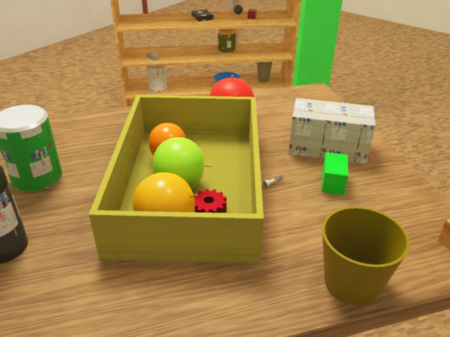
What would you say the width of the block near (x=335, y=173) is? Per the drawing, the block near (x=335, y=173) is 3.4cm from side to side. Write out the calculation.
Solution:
Physical span = 3.4 cm (from the question)
So the width is 3.4 cm.
